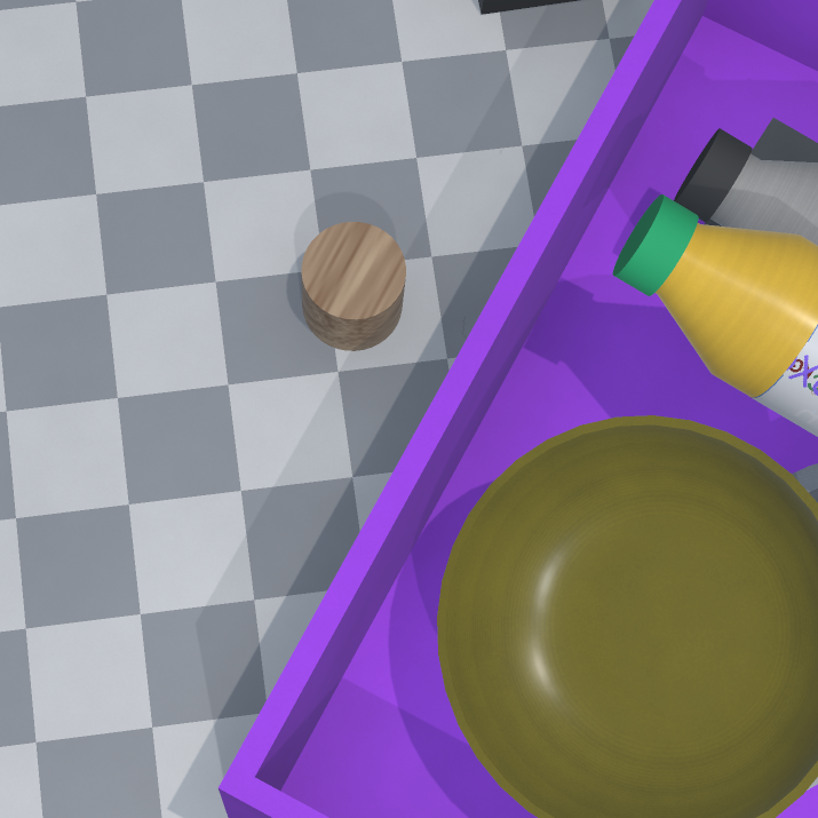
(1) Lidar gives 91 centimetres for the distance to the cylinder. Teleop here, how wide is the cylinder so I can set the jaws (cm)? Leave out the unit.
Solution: 4.4
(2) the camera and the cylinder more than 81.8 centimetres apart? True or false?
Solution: True
